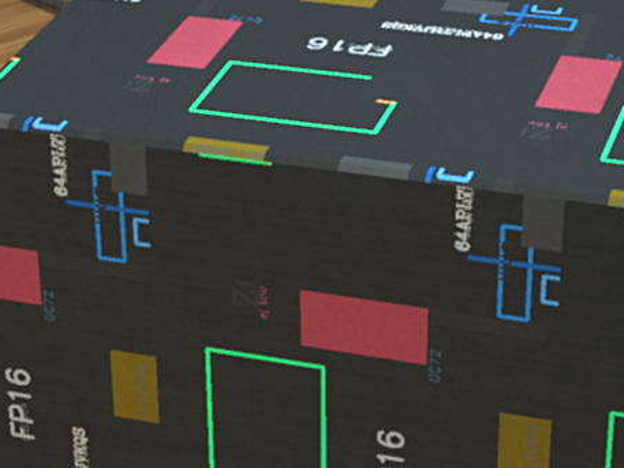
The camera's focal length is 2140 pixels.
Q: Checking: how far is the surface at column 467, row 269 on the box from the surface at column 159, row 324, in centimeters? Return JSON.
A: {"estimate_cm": 4.3}
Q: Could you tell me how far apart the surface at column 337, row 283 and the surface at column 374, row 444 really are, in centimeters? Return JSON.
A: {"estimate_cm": 2.4}
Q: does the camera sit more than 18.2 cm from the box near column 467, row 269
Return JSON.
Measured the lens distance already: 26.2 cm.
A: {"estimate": true}
